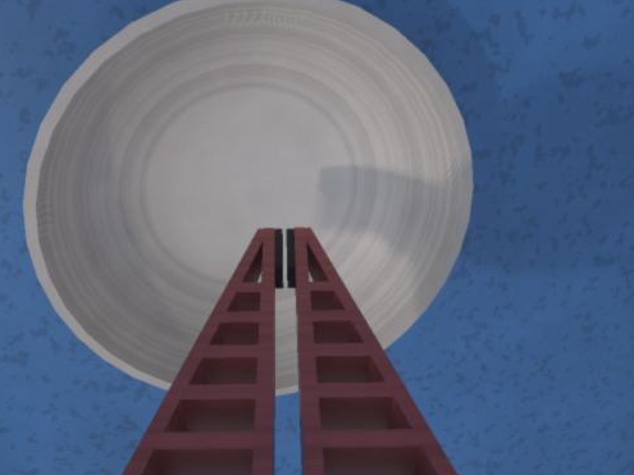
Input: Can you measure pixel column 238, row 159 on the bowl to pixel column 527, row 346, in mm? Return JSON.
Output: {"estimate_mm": 162}
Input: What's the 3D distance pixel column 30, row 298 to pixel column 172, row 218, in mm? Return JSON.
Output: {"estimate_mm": 59}
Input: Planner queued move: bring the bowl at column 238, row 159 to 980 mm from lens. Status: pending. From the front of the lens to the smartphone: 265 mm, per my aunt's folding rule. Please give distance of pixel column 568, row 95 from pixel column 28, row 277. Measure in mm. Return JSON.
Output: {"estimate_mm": 198}
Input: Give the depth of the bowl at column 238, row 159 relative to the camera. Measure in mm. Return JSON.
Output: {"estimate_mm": 162}
